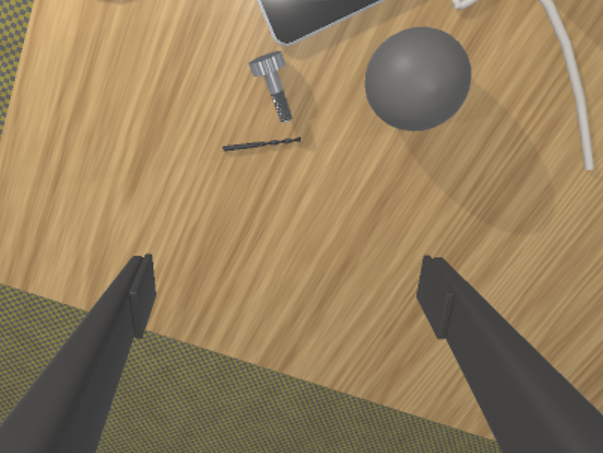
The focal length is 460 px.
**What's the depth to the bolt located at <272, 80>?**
12.3 inches

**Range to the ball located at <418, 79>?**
10.9 inches

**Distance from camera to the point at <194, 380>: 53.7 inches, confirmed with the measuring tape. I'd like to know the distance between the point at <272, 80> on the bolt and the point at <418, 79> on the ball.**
3.8 inches

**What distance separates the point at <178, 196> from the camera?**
14.3 inches

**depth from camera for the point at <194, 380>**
53.7 inches

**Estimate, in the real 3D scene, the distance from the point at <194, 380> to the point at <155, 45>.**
48 inches

